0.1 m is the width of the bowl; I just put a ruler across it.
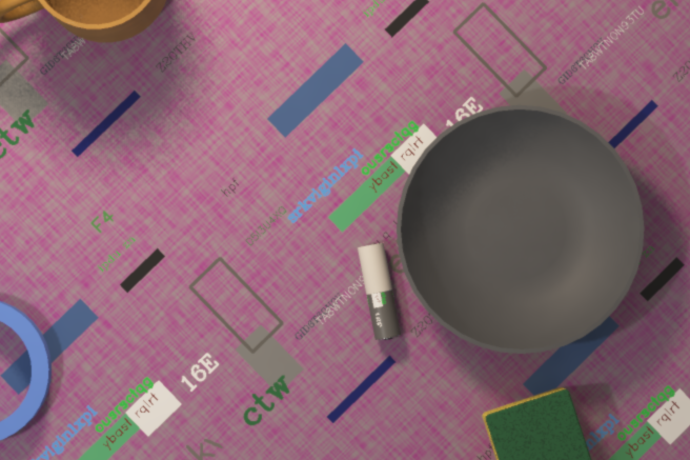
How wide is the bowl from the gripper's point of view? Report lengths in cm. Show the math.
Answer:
Real size ≈ 10.0 cm (from the question)
There's nothing to calculate: the width is 10.0 cm.
